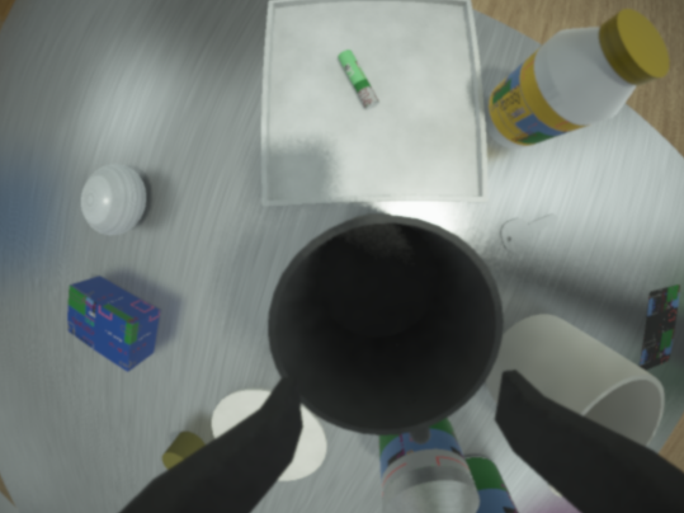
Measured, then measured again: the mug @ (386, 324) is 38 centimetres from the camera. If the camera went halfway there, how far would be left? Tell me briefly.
It works out to 19 centimetres.
